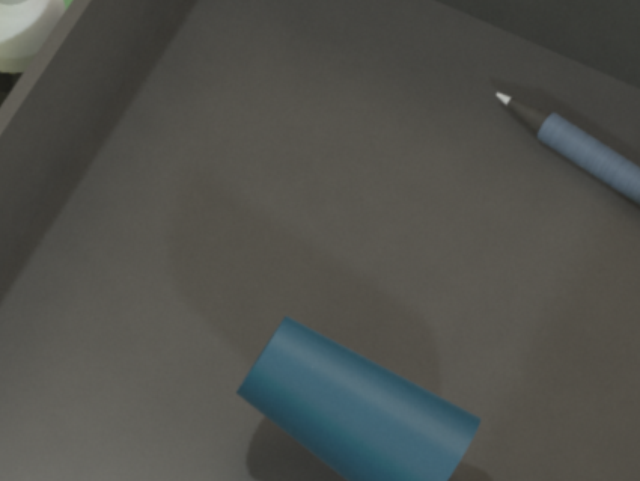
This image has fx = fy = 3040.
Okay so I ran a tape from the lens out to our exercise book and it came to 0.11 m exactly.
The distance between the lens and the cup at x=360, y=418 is 1.49 m.
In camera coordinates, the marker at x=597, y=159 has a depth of 1.65 m.
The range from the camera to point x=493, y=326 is 1.61 m.
